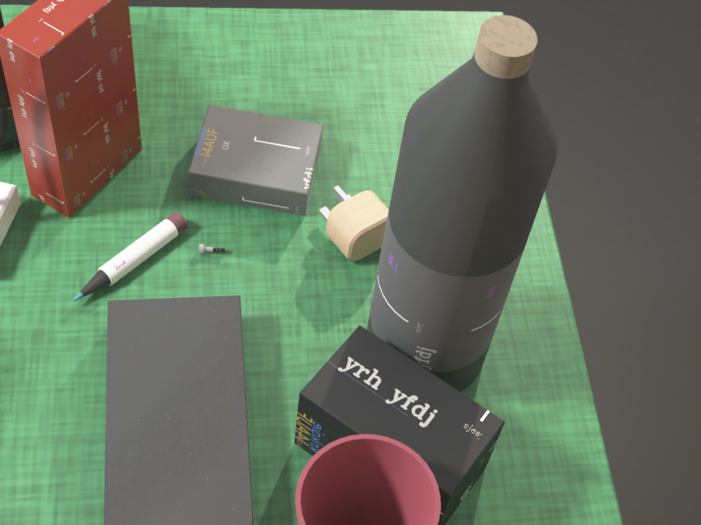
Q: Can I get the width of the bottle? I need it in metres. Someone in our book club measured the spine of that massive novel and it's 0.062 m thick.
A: Probably around 0.085 m.
